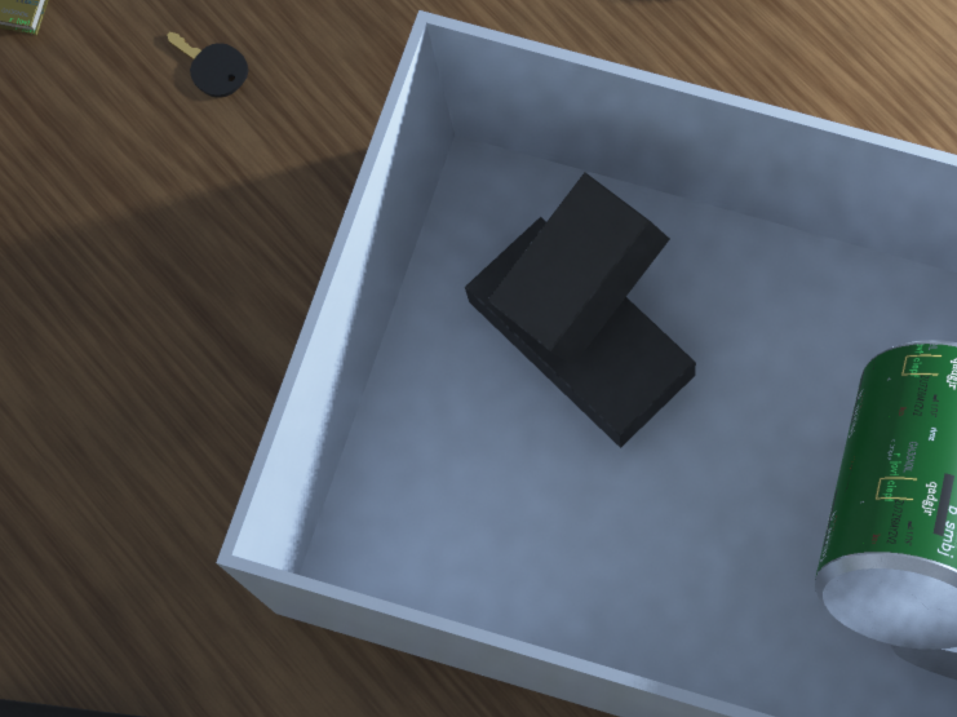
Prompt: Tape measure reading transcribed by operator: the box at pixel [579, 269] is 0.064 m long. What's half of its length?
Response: 0.032 m

